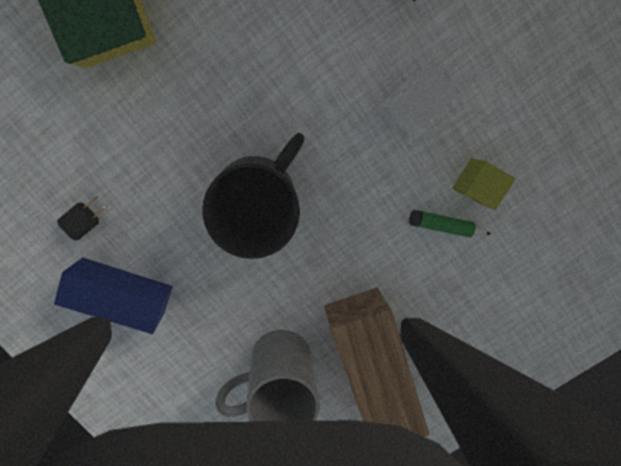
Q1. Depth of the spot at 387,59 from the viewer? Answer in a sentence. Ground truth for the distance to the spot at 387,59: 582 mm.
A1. The range from the camera to the spot at 387,59 is 582 mm.

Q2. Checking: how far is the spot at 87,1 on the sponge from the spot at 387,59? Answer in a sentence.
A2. Measured point to point, the spot at 87,1 on the sponge and the spot at 387,59 are 356 mm apart.

